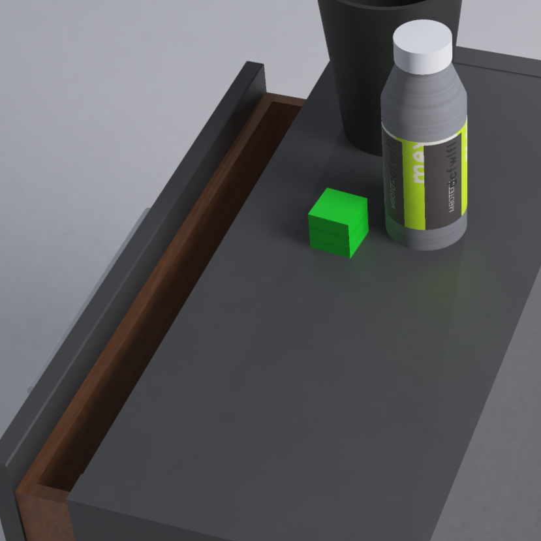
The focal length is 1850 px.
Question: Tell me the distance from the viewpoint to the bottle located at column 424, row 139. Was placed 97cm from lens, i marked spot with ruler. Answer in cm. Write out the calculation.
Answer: Depth = 97.0 cm, as given
So the depth is 97.0 cm.
